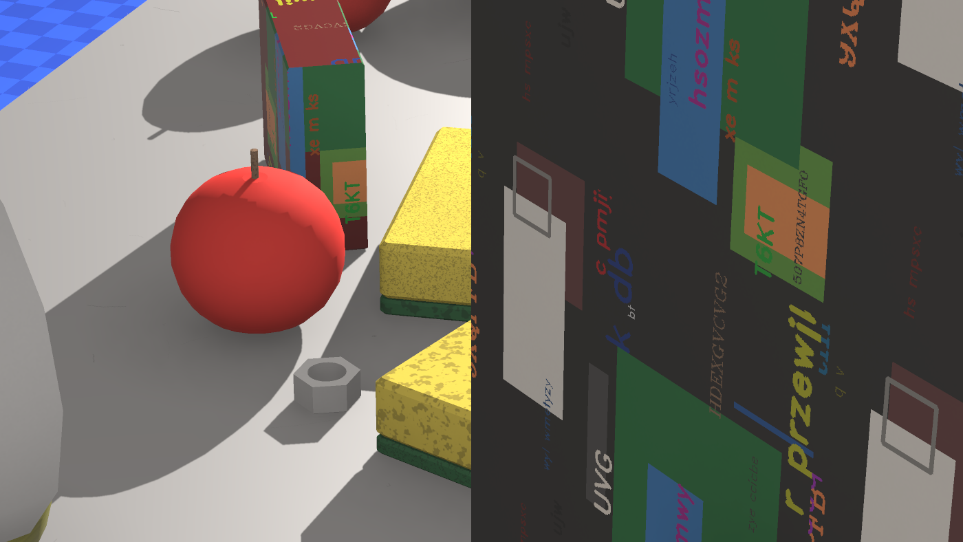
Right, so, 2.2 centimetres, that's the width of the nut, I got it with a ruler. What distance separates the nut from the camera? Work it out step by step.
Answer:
Real size = 2.2 cm (your figure)
Edge pixels: (294, 387), (360, 383)
Size in pixels = √((360 − 294)² + (387 − 383)²) = 66 px
Focal length ≈ 2750 px
Depth = focal length × real size / size in pixels = 2750 × 2.2 / 66 = 91.7 cm
